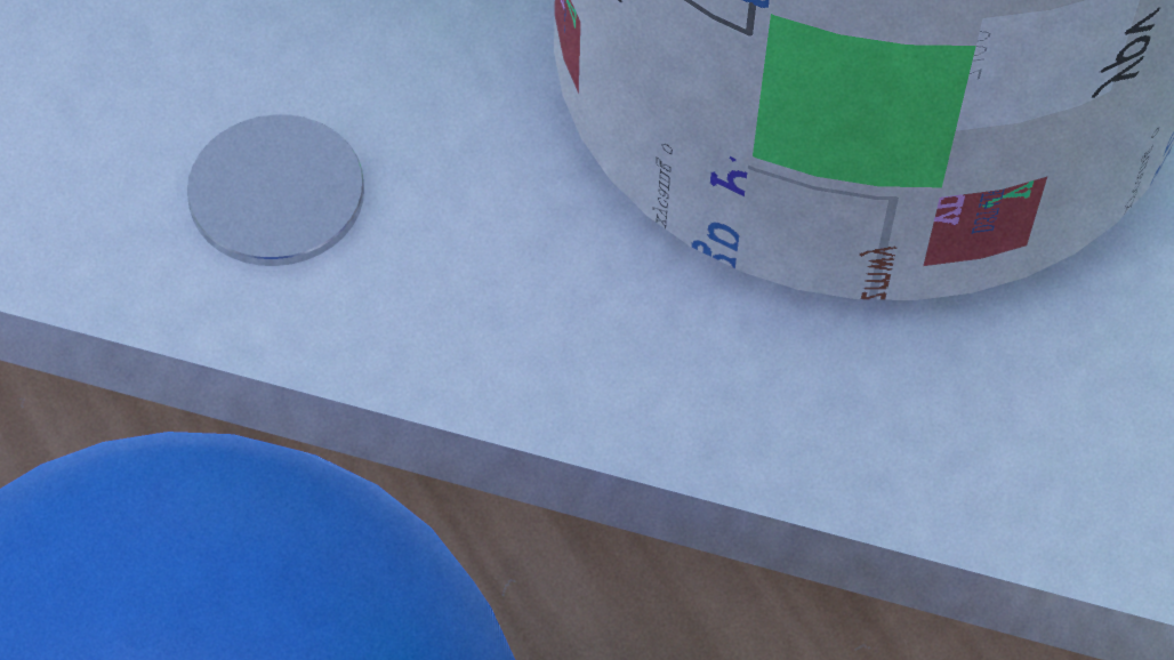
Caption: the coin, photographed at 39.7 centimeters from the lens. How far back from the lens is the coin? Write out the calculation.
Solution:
Distance from the camera ~ 39.7 cm (your figure)
Answer: 39.7 cm
